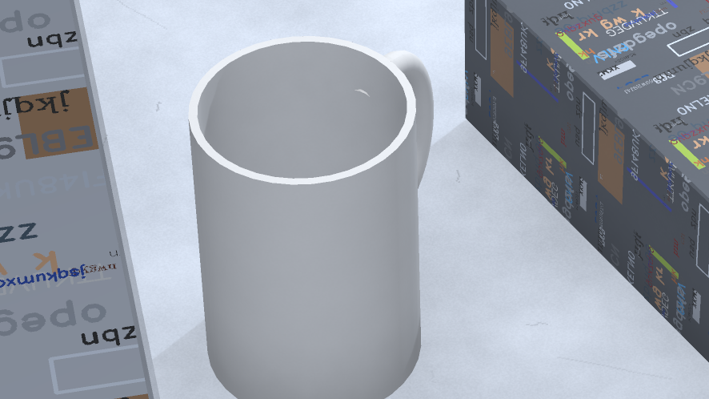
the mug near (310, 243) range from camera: 1116 millimetres
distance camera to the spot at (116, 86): 1309 millimetres
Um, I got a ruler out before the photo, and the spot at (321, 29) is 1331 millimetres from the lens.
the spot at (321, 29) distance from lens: 1331 millimetres
